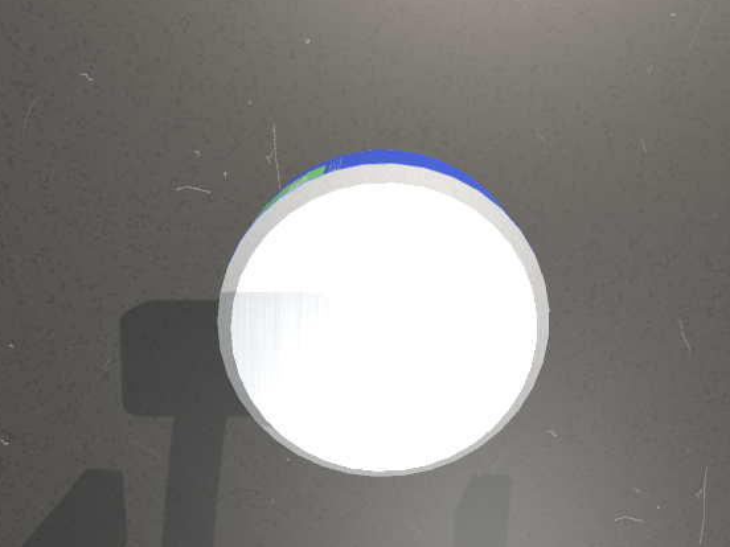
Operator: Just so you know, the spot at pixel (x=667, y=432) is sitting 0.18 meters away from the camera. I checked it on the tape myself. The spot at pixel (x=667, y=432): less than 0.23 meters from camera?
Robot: Yep.
